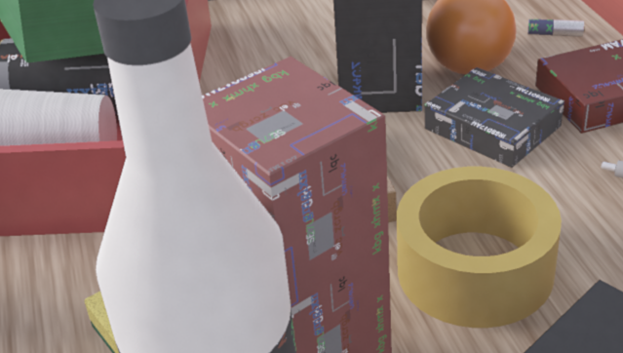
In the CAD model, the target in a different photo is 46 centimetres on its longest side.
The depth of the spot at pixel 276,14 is 93 centimetres.
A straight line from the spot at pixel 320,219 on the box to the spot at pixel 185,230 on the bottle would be 9.2 centimetres long.
